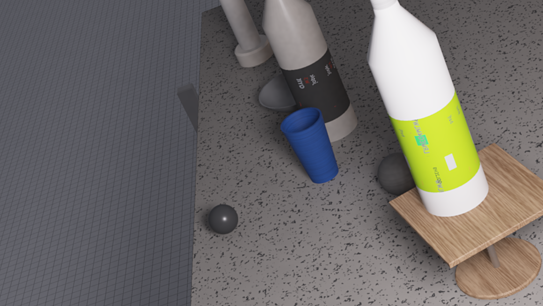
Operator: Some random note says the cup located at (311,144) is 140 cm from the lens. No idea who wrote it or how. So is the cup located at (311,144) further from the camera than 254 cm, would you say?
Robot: Nope
